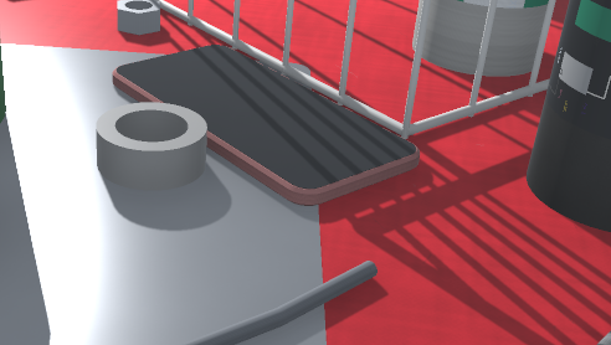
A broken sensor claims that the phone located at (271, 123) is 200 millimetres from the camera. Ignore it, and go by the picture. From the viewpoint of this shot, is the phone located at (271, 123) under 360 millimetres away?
nope

